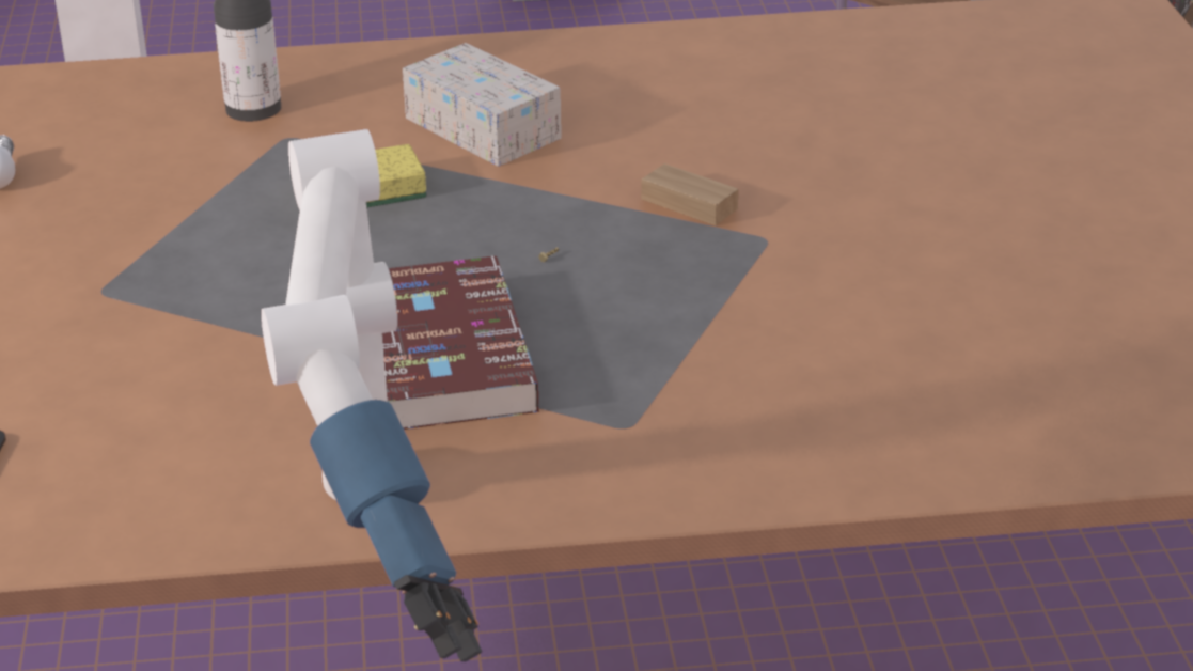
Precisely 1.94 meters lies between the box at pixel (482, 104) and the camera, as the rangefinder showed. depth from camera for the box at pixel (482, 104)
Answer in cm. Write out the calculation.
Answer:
Depth = 194.0 cm, as given
There's nothing to calculate: the depth is 194.0 cm.
